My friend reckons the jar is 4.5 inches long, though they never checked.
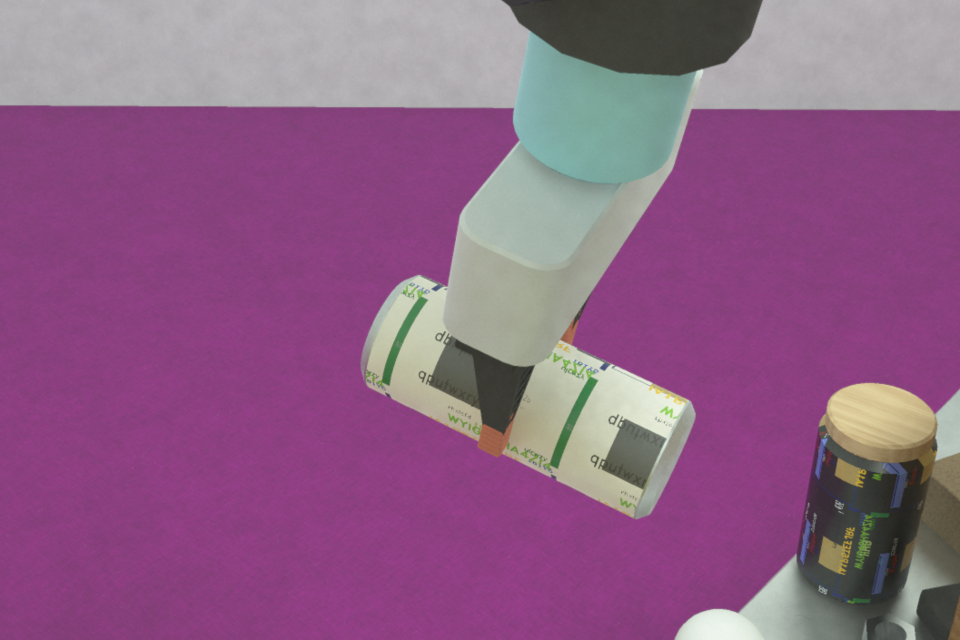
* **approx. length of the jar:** 6.1 inches
